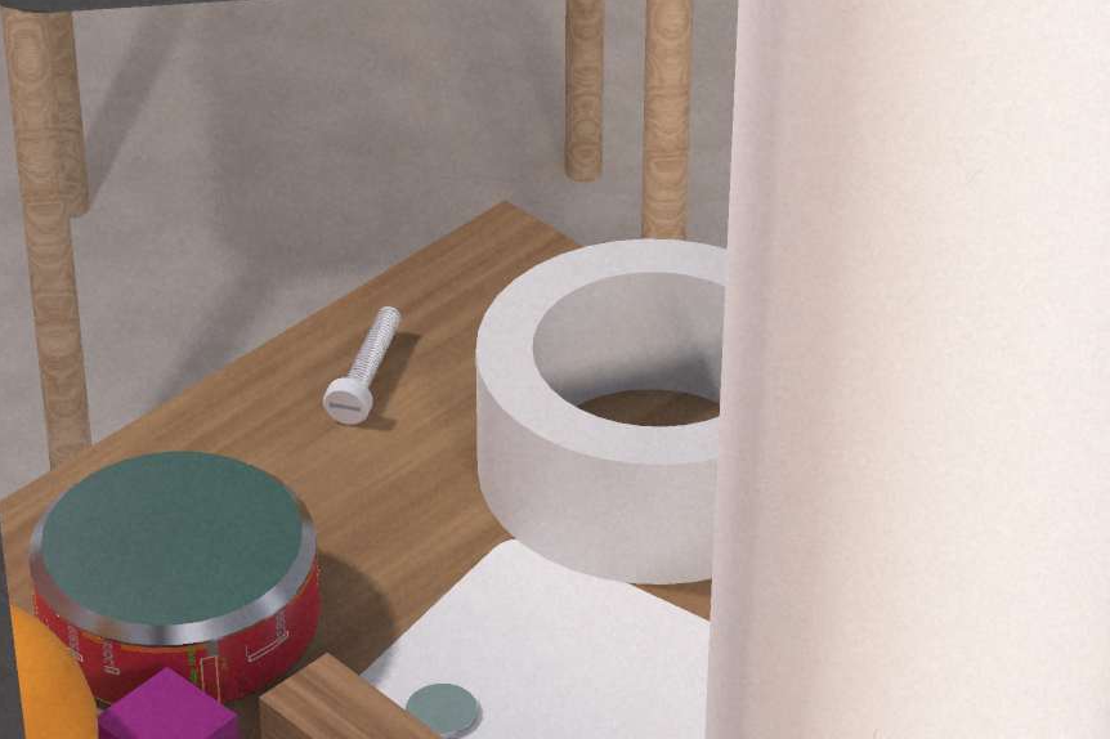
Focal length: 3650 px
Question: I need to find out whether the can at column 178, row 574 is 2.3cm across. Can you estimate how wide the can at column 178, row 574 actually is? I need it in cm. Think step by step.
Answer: Distance ~ 106.9 cm
Opposite edges: (31, 578), (318, 578)
Apparent span = 318 - 31 = 287 px
Real span = distance * apparent span / focal length = 106.9 * 287 / 3650 = 8.4 cm
